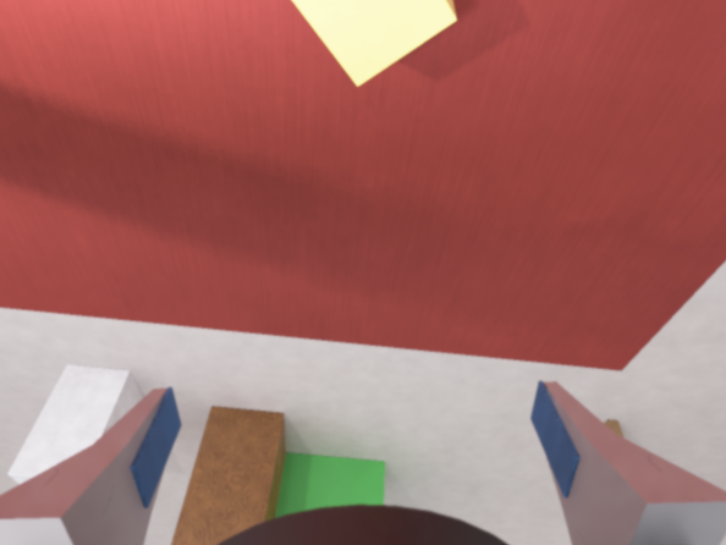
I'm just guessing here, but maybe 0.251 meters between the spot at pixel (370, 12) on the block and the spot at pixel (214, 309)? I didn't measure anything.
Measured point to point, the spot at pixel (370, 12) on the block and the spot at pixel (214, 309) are 0.265 meters apart.
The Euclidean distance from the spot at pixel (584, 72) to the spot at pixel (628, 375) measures 1.712 meters.
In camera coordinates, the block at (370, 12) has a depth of 0.172 meters.
